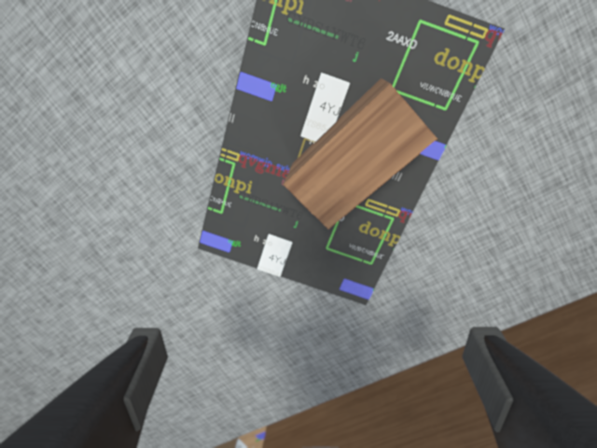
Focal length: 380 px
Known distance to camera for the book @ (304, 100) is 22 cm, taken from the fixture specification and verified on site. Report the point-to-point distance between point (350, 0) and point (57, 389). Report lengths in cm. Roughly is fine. 43 cm
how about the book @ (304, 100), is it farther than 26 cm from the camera no
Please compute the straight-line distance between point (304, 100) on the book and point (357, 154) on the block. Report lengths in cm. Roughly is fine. 6 cm
